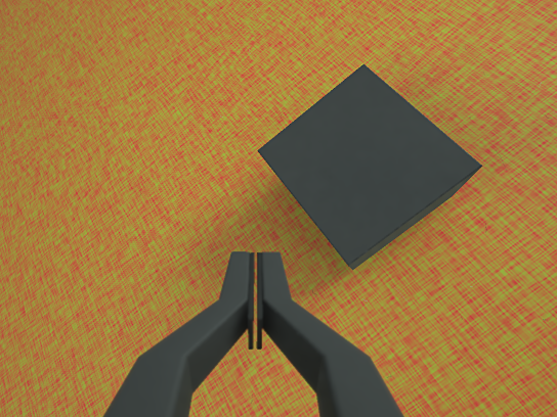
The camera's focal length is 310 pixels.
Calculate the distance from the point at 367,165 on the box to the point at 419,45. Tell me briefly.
About 146 mm.
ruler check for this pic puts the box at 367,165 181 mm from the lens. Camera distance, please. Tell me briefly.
According to the information above, 181 mm.
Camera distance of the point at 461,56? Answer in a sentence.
It's 246 mm away.
